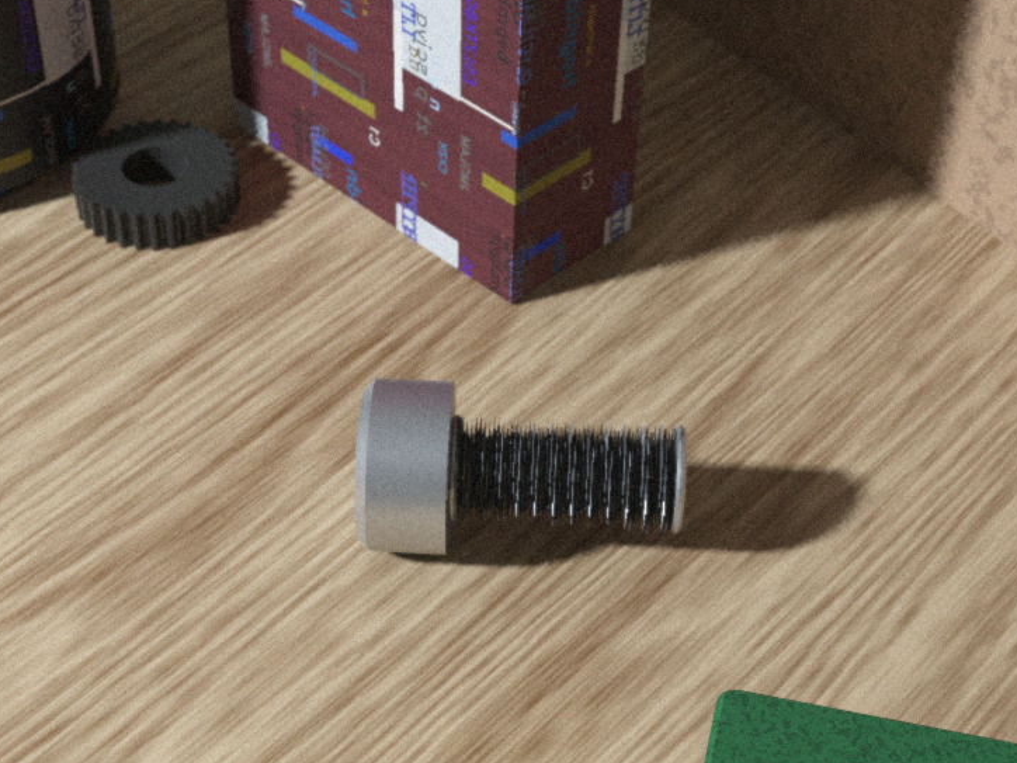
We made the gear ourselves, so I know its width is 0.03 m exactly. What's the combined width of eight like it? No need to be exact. 0.24 m
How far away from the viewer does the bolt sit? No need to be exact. approximately 0.3 m
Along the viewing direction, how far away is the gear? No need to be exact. approximately 0.36 m
